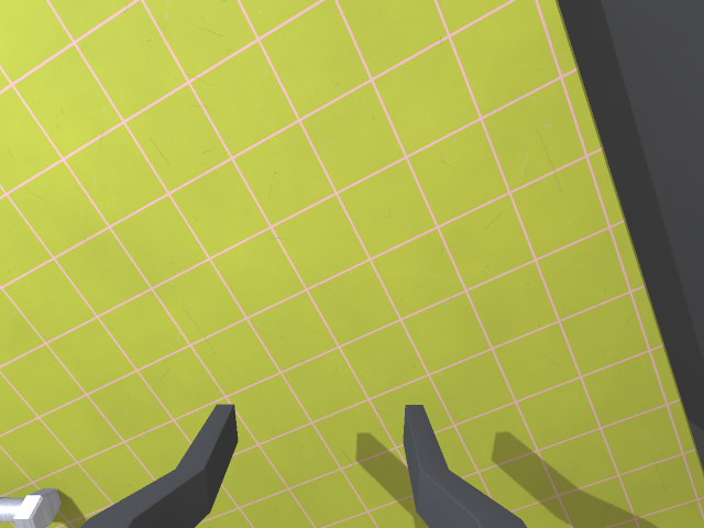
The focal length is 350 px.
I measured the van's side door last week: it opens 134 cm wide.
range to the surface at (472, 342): 17.5 cm
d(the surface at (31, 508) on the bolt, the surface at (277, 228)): 21.1 cm
